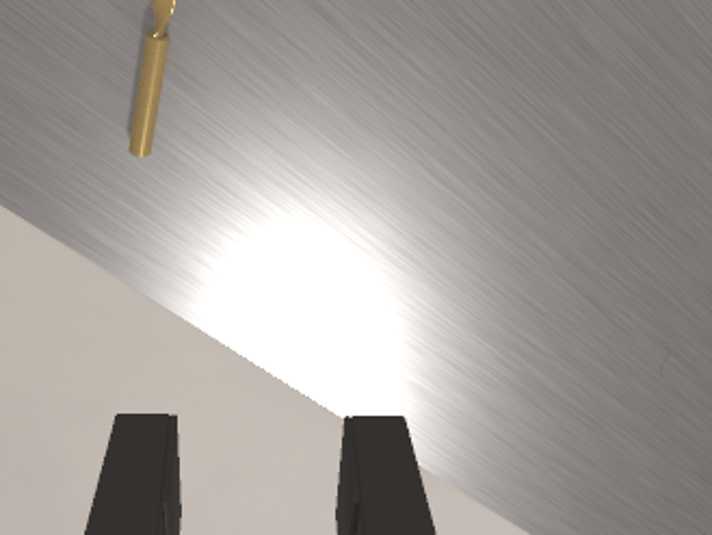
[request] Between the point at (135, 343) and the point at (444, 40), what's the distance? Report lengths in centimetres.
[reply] 10.7 cm.
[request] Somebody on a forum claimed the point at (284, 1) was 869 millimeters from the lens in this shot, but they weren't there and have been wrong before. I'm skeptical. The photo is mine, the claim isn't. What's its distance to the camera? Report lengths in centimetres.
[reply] 17.5 cm.
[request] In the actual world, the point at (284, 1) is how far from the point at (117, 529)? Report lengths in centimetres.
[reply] 10.3 cm.
